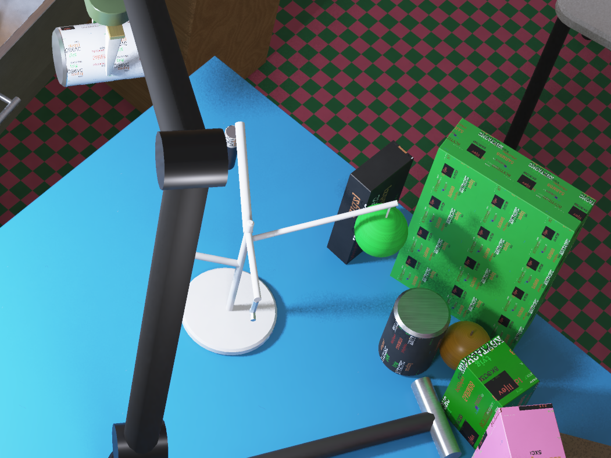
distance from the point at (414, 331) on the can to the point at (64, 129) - 1.28 m.
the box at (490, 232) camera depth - 2.28 m.
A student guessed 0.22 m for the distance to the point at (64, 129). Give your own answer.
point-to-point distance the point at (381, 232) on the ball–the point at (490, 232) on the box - 0.14 m.
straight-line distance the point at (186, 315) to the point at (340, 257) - 0.23 m.
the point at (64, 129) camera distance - 3.39 m.
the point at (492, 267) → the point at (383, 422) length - 0.24 m.
